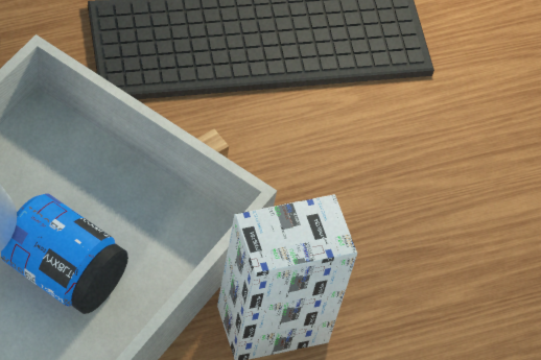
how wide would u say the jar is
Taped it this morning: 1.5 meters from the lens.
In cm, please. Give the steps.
Depth = 150.0 cm (your figure)
Edge pixels: (40, 286), (86, 220)
Apparent size = √((86 − 40)² + (286 − 220)²) = 80 px
Focal length ≈ 1560 px
Real size = depth × apparent size / focal length = 150.0 × 80 / 1560 = 7.7 cm
